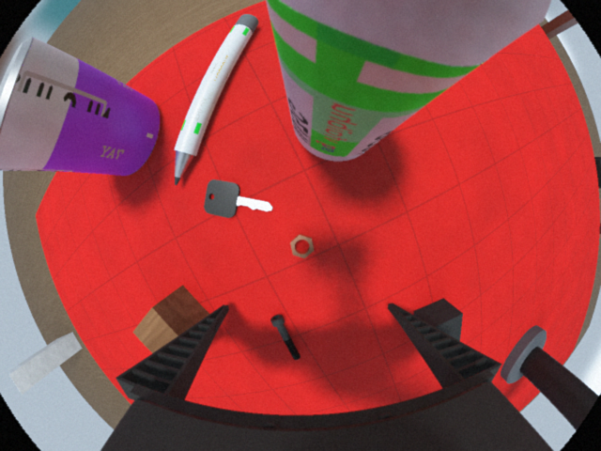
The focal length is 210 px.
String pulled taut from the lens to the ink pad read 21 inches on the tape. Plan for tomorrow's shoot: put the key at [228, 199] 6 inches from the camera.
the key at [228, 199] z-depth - 5 inches
